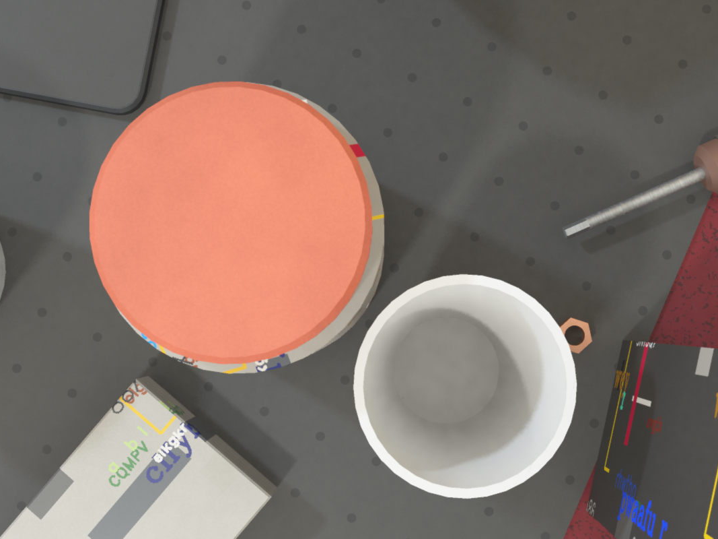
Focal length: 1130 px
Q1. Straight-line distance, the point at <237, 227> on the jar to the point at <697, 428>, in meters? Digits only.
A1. 0.148

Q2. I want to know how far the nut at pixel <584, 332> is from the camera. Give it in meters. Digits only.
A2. 0.456

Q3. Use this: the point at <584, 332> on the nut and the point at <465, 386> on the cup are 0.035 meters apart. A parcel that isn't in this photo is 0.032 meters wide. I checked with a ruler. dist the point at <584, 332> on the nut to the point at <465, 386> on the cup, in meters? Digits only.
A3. 0.035

